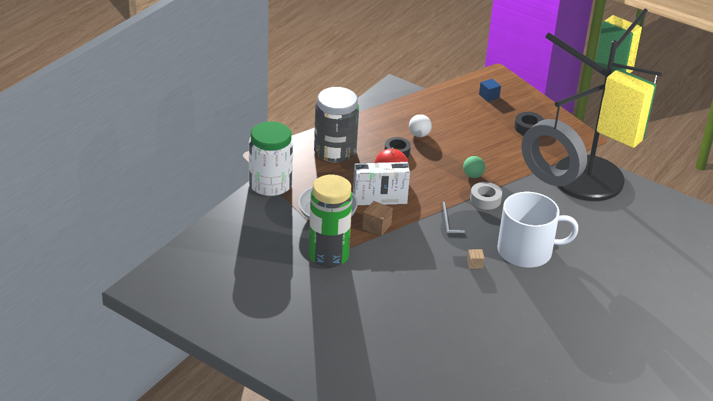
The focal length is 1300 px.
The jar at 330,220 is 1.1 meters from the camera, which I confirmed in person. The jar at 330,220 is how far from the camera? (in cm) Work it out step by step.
Distance from the camera ≈ 110.0 cm (as stated)
So the depth is 110.0 cm.
